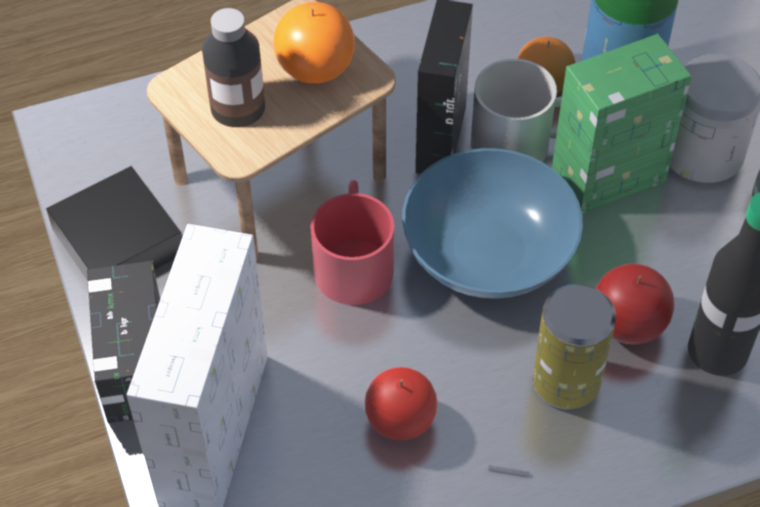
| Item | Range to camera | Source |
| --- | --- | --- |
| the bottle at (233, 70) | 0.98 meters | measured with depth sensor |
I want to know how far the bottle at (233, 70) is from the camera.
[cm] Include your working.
Depth = 98.0 cm (as stated)
Answer: 98.0 cm
